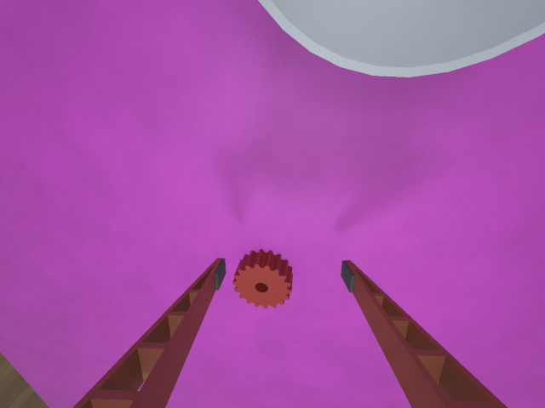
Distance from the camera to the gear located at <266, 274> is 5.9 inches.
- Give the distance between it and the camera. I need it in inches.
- 5.9 inches
